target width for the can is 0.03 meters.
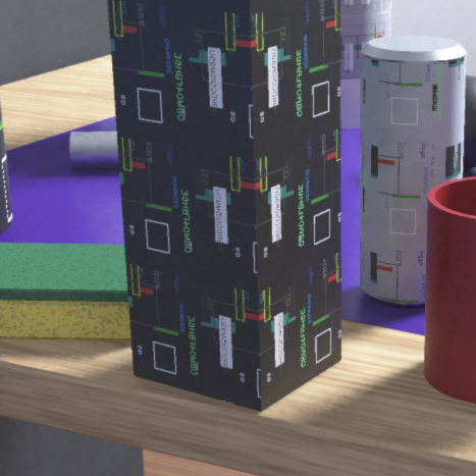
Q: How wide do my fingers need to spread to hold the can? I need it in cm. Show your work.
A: Depth ≈ 65.8 cm
Edges: (360, 172), (462, 172)
Size in the image = 462 − 360 = 102 px
Focal length ≈ 1290 px
True size = depth × size in the image ÷ focal length = 65.8 × 102 ÷ 1290 = 5.2 cm
